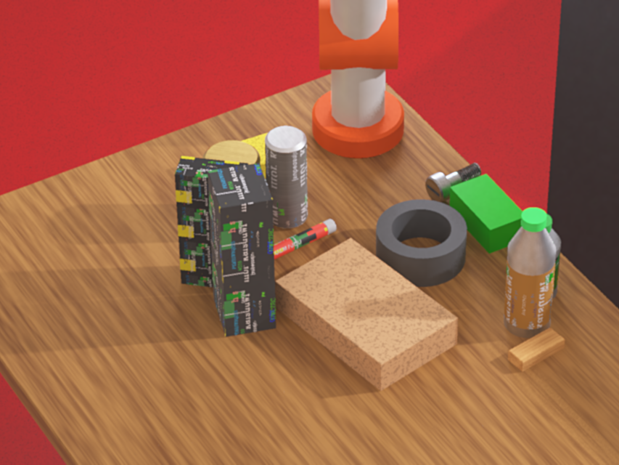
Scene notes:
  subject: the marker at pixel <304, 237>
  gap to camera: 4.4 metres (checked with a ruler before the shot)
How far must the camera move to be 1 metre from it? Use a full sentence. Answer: That comes to 3.4 metres.
